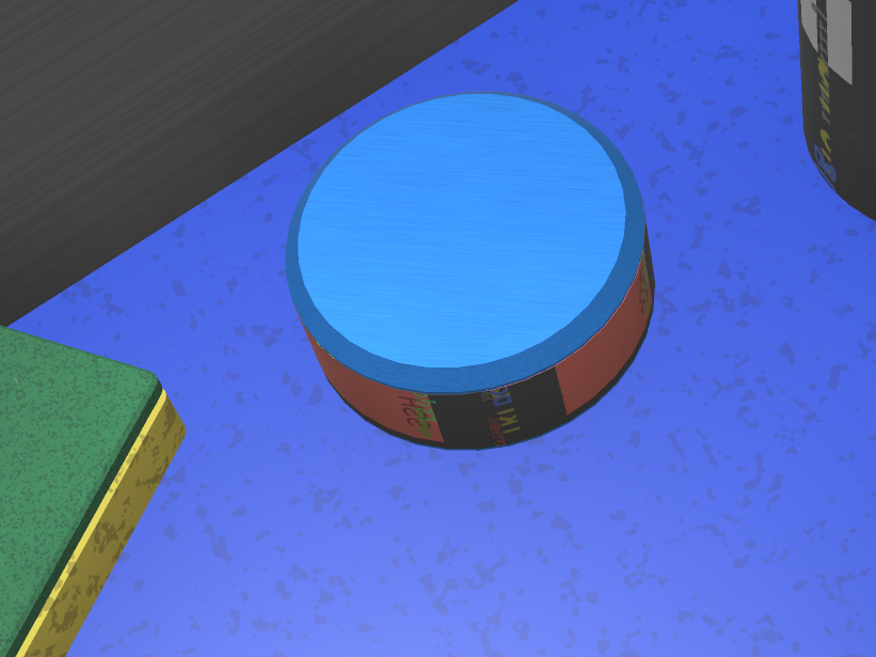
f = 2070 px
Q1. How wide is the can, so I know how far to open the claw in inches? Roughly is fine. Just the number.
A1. 3

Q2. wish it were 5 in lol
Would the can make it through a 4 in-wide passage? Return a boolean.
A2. true

